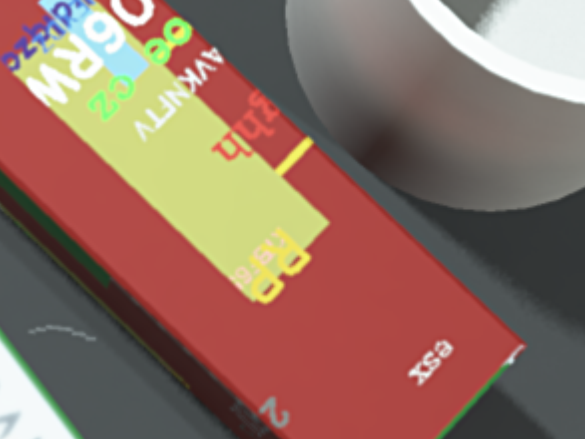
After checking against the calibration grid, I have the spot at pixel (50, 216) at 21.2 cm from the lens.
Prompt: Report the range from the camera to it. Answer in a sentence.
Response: The spot at pixel (50, 216) is at a depth of 21.2 cm.

